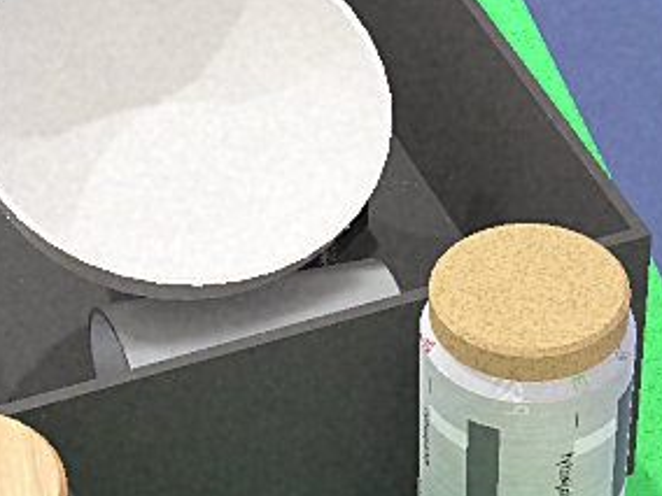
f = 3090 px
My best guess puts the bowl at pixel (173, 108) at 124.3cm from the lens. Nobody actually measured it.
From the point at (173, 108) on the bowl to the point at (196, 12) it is 3.9cm.
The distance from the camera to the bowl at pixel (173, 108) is 121.5cm.
